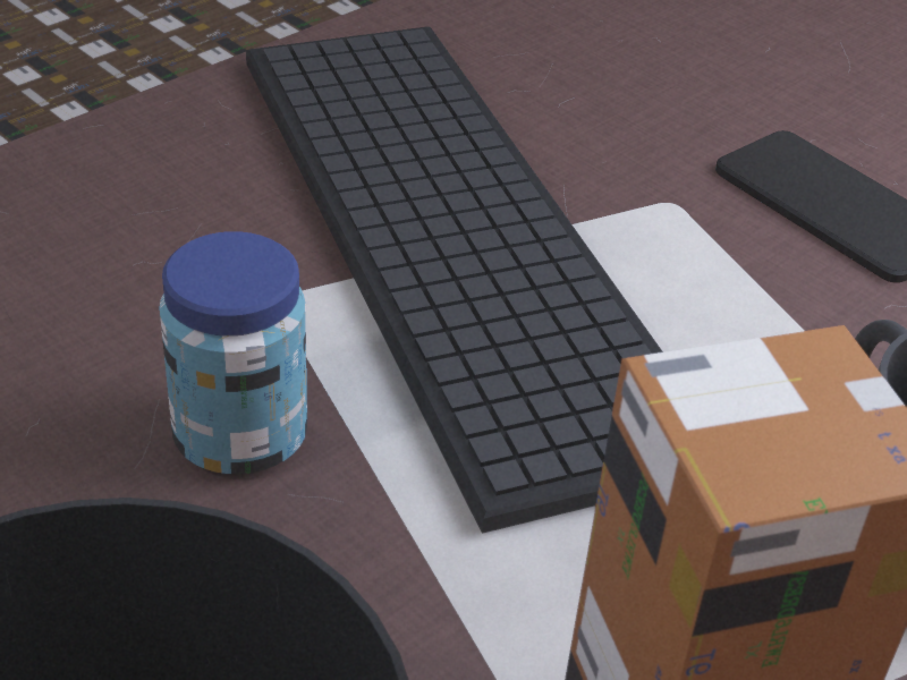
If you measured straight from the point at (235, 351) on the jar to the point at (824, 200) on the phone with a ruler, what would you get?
approximately 40.8 cm
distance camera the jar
approximately 60.2 cm
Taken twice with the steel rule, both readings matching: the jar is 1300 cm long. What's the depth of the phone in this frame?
approximately 84.5 cm
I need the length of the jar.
That 1300 cm doesn't fit this picture. I'd estimate 11.1 cm.
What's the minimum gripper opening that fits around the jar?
approximately 6.2 cm
